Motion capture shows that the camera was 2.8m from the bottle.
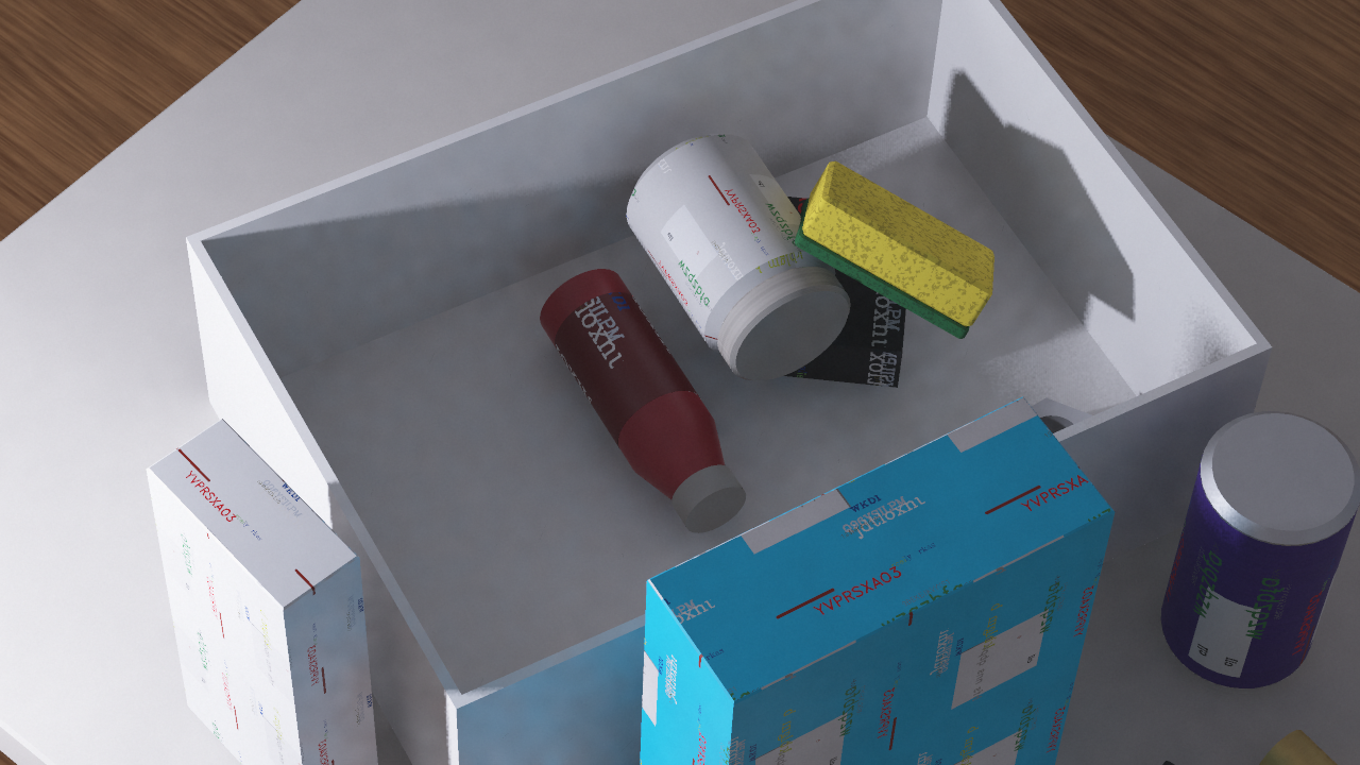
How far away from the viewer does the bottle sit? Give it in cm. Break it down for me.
Distance from the camera = 280.0 cm, as given
So the depth is 280.0 cm.
